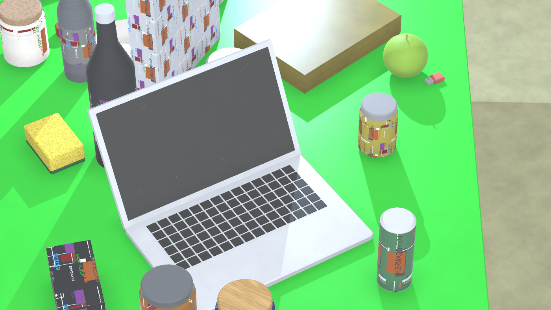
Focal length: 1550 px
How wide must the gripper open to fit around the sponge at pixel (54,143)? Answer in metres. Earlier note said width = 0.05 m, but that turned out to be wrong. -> About 0.07 m.
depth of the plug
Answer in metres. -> About 2.67 m.
